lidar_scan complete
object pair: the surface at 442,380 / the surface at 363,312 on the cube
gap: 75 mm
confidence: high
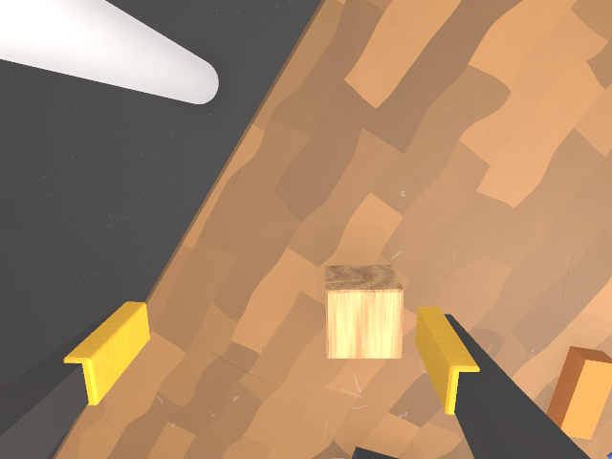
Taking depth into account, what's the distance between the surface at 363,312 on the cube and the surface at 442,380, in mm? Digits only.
75

